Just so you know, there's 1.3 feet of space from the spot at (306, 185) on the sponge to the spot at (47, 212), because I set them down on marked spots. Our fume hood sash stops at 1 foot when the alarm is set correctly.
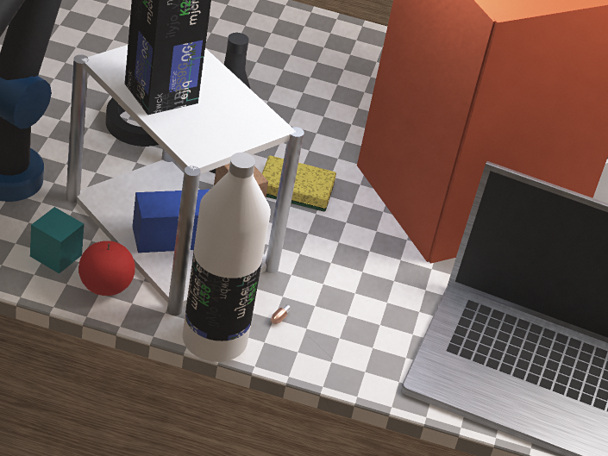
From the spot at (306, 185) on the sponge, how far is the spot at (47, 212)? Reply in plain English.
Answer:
Straight line: 1.3 feet.
